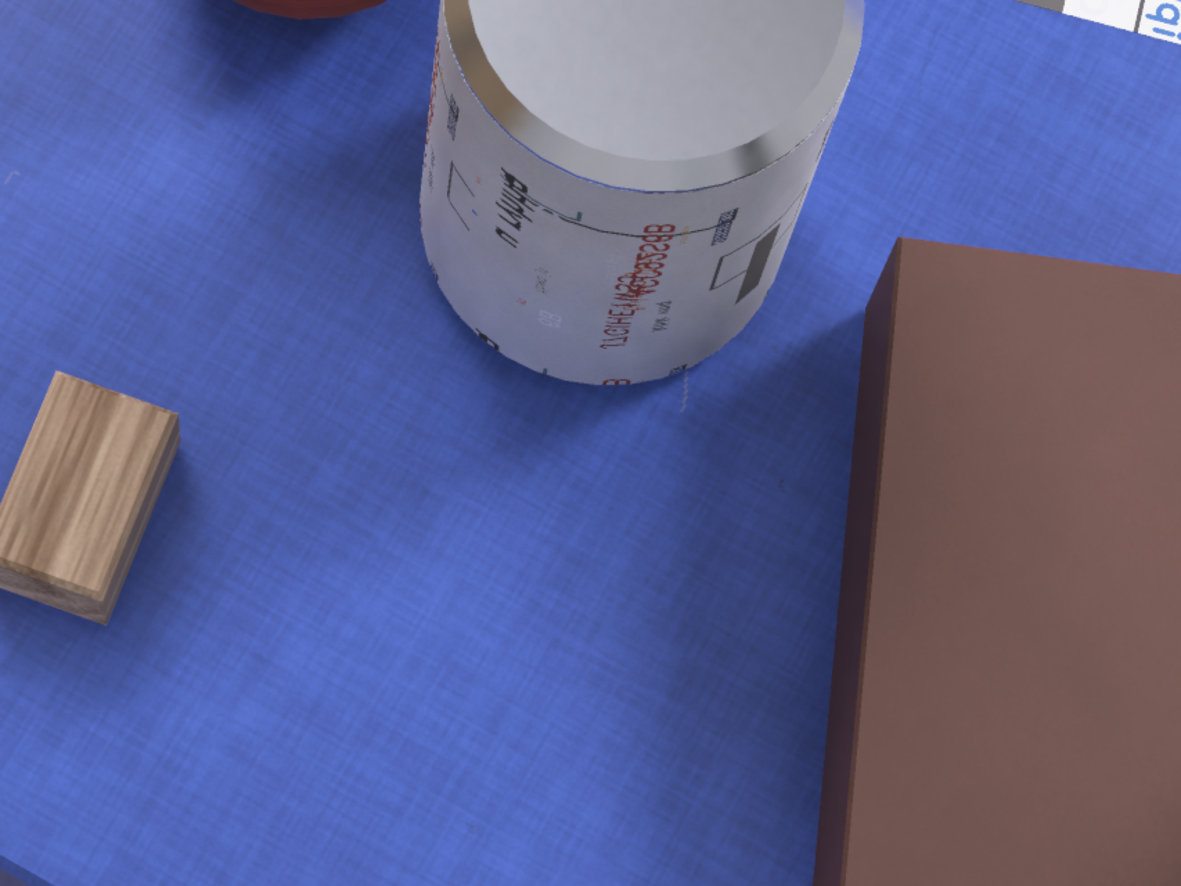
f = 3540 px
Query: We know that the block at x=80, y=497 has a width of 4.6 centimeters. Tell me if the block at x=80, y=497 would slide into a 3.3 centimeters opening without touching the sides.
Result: no
